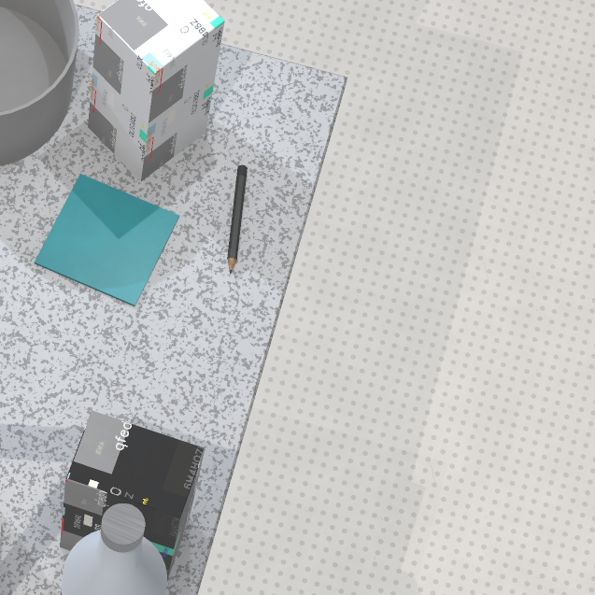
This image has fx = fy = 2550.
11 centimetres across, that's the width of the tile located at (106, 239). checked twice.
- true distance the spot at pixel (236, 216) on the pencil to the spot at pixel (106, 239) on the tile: 13 centimetres.
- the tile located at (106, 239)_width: 11 centimetres.
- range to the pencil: 255 centimetres.
